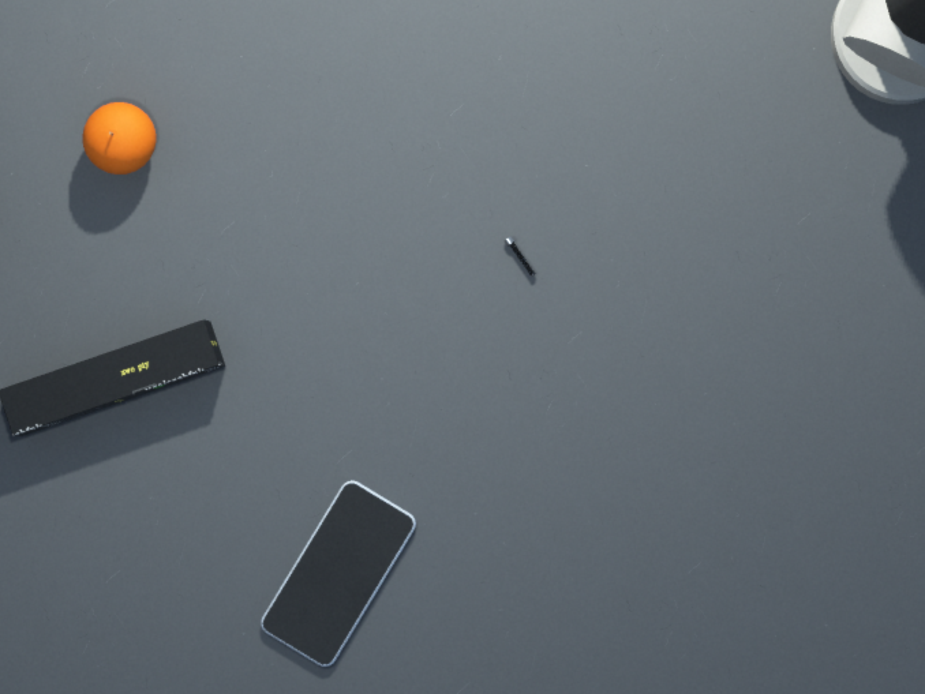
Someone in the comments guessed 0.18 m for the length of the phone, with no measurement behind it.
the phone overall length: 0.16 m
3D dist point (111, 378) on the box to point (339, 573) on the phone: 0.27 m
